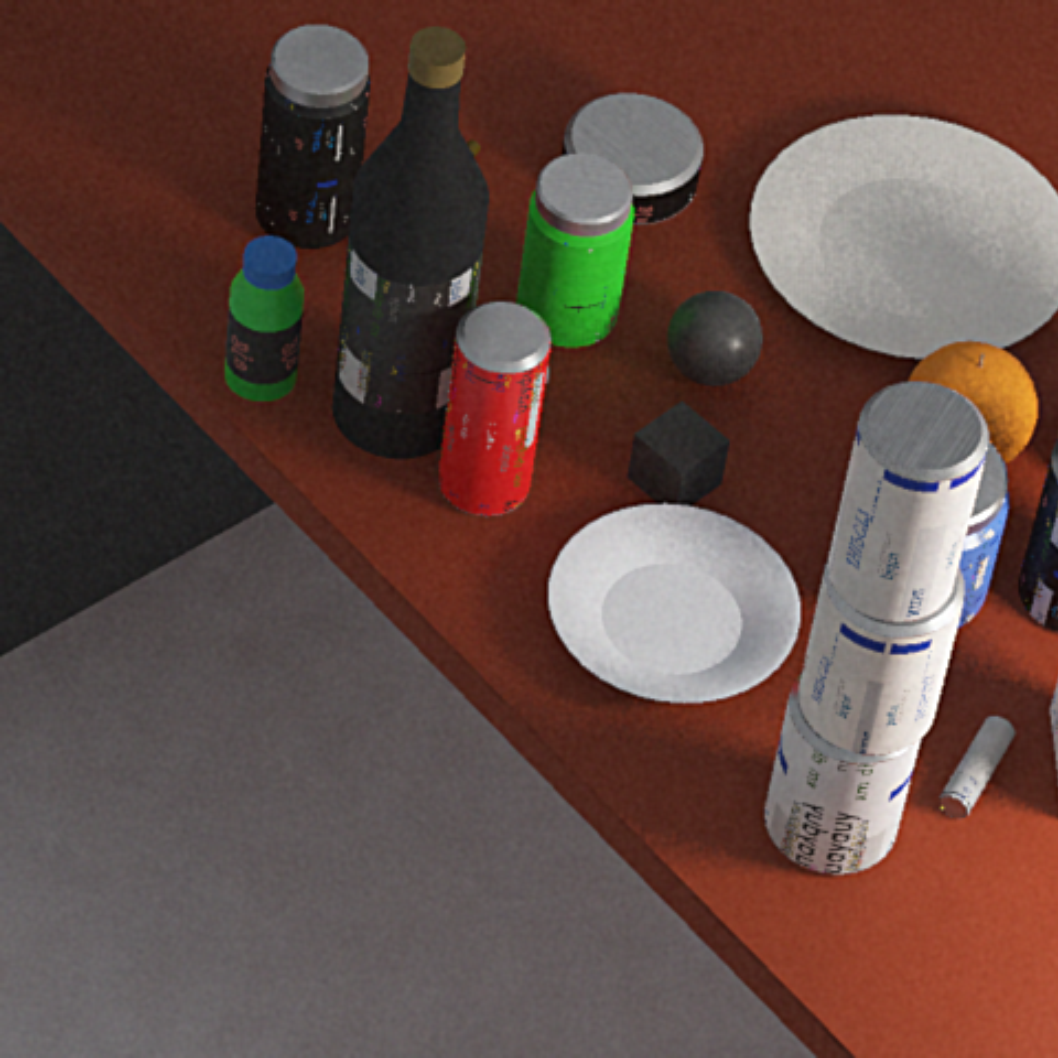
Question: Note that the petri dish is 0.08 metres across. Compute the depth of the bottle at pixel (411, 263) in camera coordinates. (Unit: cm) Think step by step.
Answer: Real size ≈ 7.5 cm
Endpoints: (348, 236), (482, 249)
Apparent size = √((482 − 348)² + (249 − 236)²) = 135 px
Focal length ≈ 5100 px
Depth = focal length × real size / apparent size = 5100 × 7.5 / 135 = 283.3 cm
